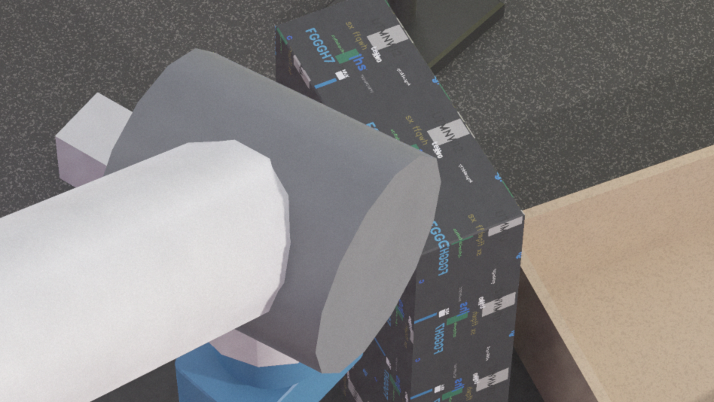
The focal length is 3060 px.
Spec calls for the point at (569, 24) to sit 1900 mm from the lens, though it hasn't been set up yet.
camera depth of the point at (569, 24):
1829 mm
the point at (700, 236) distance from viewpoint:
1730 mm
